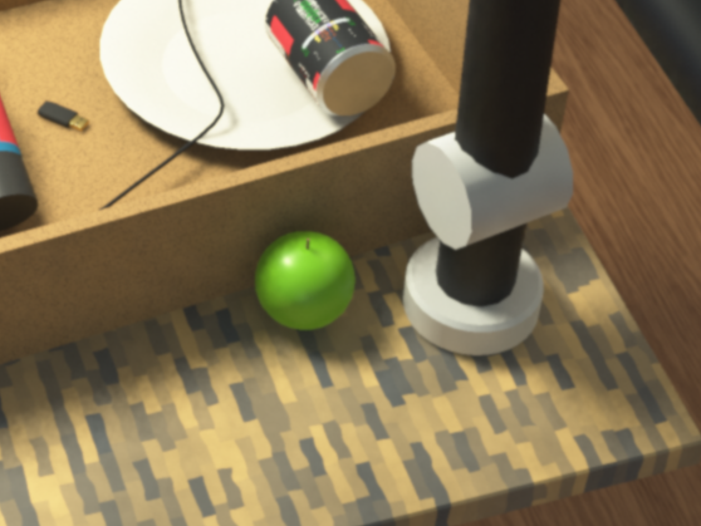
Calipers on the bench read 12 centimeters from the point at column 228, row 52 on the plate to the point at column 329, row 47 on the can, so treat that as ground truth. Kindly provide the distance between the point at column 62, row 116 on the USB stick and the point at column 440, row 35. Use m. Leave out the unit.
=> 0.27
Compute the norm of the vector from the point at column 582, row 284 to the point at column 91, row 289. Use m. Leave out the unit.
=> 0.32
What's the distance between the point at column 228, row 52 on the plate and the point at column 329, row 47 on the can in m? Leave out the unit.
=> 0.12
